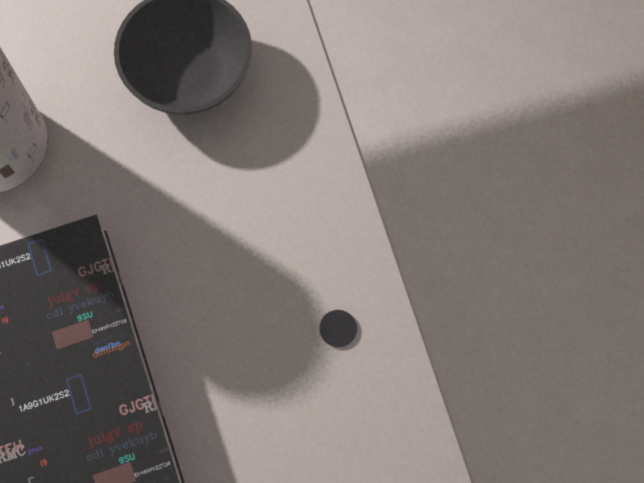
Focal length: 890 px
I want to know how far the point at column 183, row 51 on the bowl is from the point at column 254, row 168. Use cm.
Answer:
~8.9 centimetres
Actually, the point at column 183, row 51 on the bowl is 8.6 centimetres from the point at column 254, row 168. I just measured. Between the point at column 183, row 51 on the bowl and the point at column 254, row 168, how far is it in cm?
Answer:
8.6 centimetres
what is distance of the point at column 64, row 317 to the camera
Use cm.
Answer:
~46.4 centimetres
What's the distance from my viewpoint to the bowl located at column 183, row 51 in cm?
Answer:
~54.1 centimetres
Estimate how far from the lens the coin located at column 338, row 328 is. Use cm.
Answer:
~49.7 centimetres
